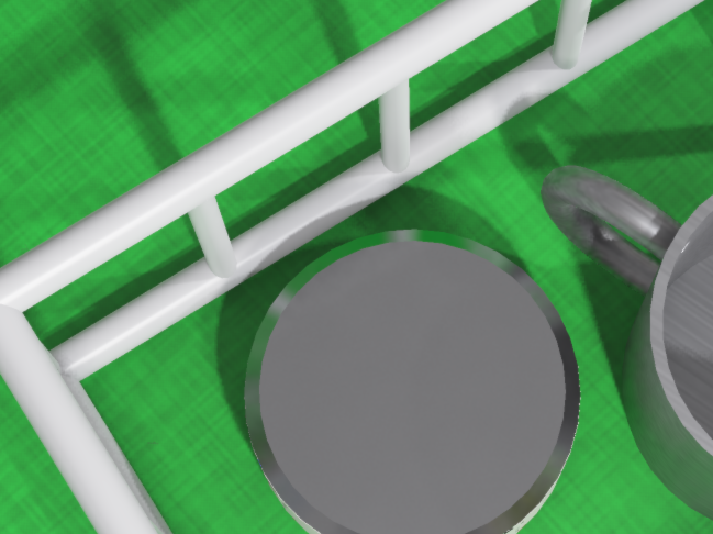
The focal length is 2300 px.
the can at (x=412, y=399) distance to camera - 58 centimetres
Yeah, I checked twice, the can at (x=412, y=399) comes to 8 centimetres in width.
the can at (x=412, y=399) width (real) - 8 centimetres
